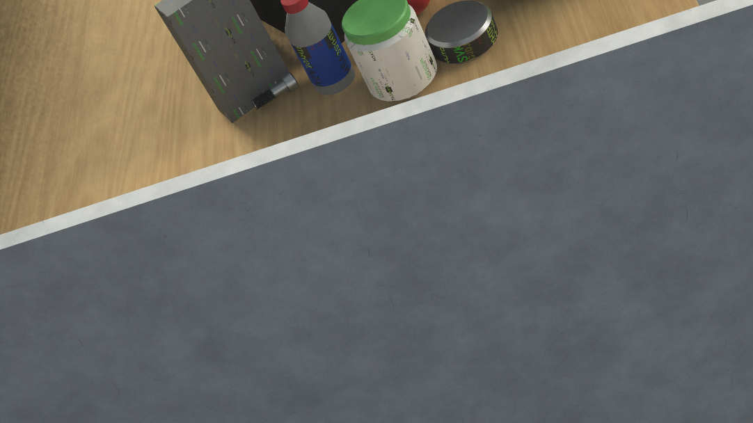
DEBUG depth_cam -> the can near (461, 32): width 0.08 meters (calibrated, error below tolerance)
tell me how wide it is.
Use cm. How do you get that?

Physical size ≈ 8.0 cm (as stated)
So the width is 8.0 cm.
